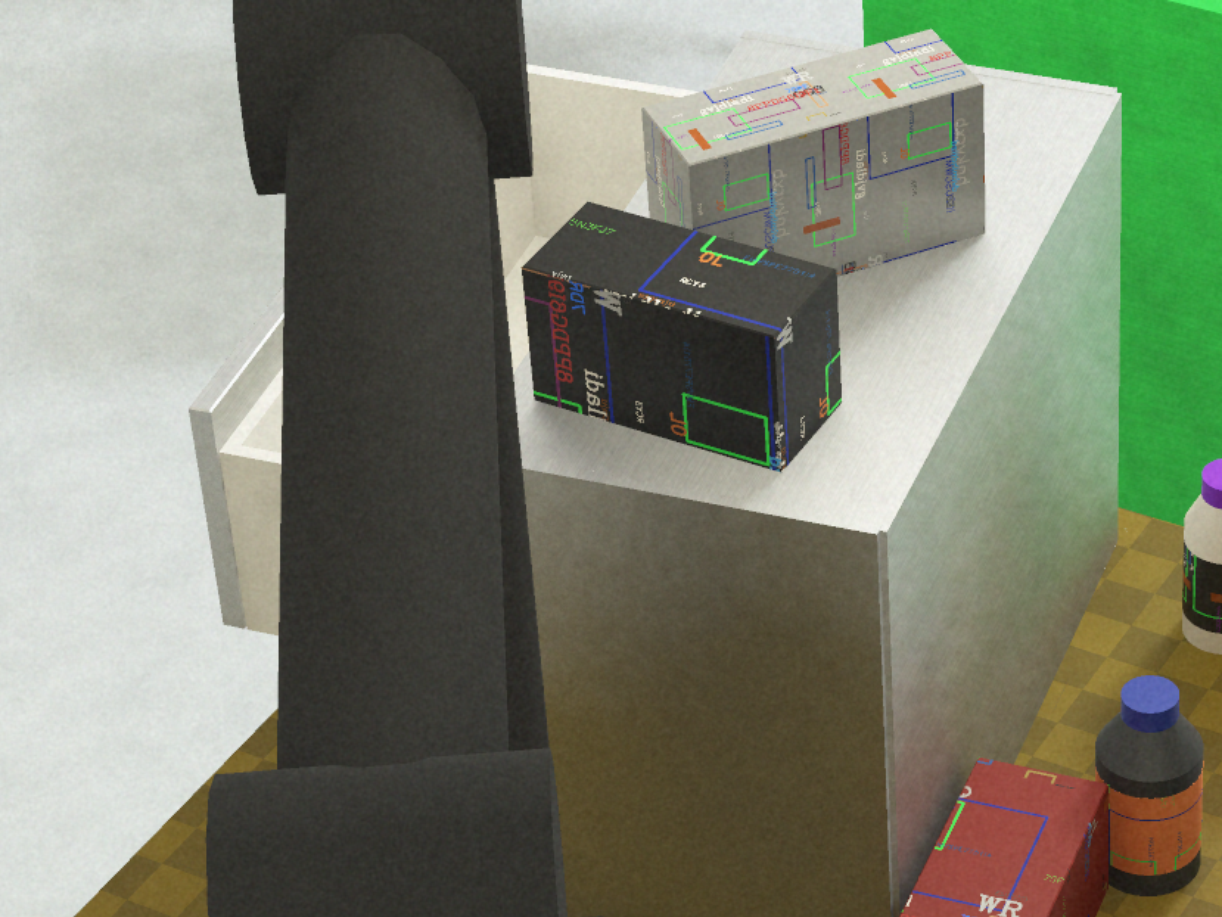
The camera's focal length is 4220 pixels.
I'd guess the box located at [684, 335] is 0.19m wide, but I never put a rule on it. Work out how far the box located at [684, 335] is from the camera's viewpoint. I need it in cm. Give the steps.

Real size ≈ 9.8 cm
Edges: (654, 434), (708, 235)
Size in pixels = sqrt((708 - 654)^2 + (434 - 235)^2) = 206 px
Distance from the camera = focal length * real size / size in pixels = 4220 * 9.8 / 206 = 200.8 cm
